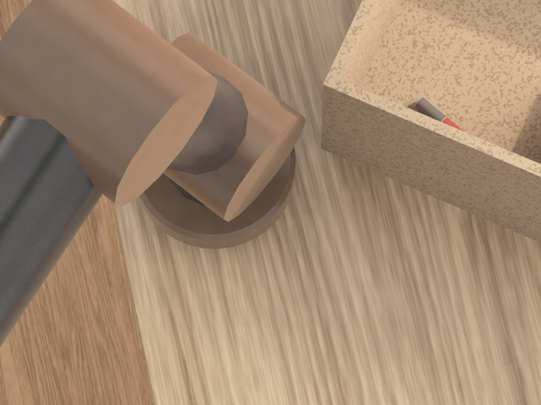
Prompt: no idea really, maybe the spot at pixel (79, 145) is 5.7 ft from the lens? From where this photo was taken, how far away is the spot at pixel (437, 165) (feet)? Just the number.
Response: 5.7

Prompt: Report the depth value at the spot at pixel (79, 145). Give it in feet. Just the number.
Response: 4.5

